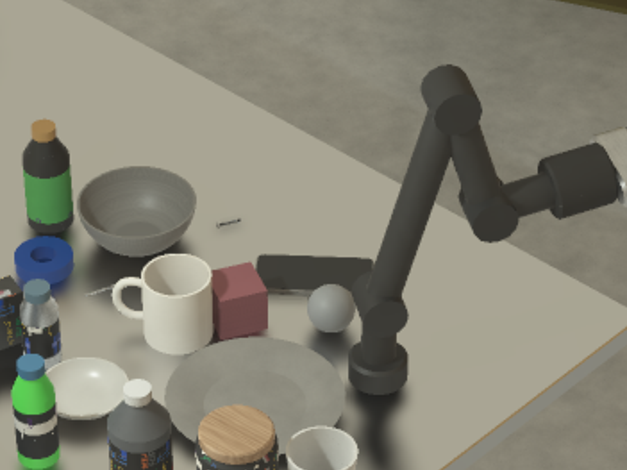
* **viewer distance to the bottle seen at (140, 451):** 2.65 meters.
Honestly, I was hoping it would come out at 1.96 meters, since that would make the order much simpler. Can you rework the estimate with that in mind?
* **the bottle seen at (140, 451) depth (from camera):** 2.65 meters.
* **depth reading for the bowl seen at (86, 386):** 2.86 meters.
